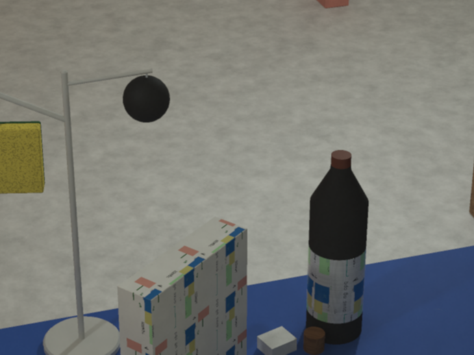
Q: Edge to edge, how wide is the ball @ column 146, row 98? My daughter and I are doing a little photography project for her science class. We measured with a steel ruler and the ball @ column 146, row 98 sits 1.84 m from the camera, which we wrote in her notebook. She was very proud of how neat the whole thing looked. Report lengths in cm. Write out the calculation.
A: Distance from the camera = 184.0 cm (as stated)
Endpoints: (123, 98), (169, 98)
Size in pixels = 169 − 123 = 46 px
Focal length ≈ 1260 px
Actual size = distance from the camera × size in pixels / focal length = 184.0 × 46 / 1260 = 6.7 cm
